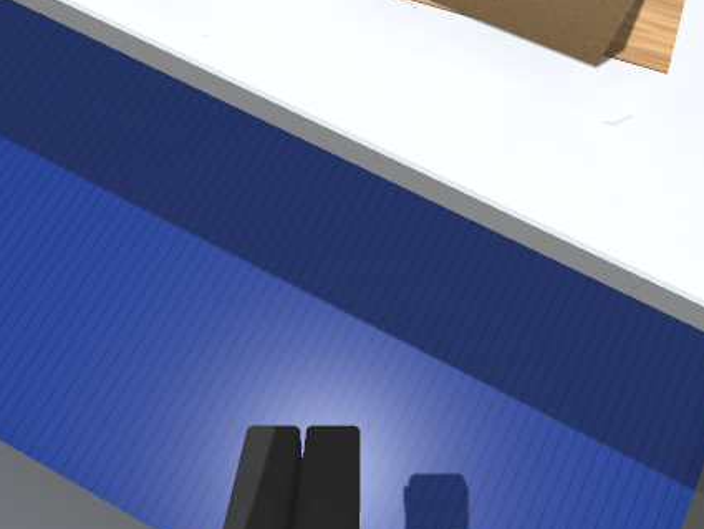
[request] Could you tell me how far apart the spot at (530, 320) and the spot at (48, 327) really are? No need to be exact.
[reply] It's about 73 centimeters.
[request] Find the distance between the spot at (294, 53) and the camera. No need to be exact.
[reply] 34 centimeters from the camera.
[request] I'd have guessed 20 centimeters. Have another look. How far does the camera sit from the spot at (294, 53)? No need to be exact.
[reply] That's 34 centimeters.
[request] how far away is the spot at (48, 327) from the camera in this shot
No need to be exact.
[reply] About 109 centimeters from the camera.
